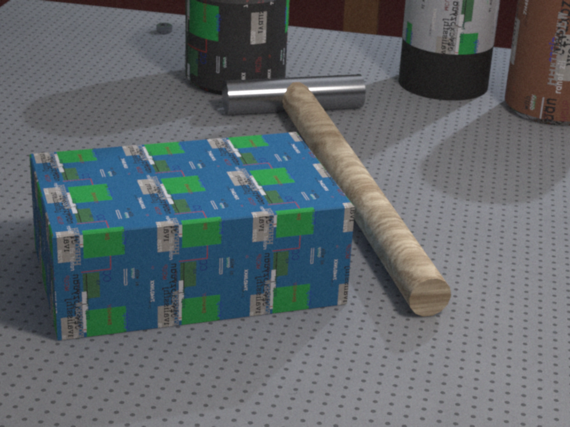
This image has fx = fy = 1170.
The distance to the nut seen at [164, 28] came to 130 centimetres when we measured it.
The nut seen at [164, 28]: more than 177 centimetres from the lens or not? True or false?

false

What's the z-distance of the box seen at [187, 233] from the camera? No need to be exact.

The camera is 75 centimetres from the box seen at [187, 233].

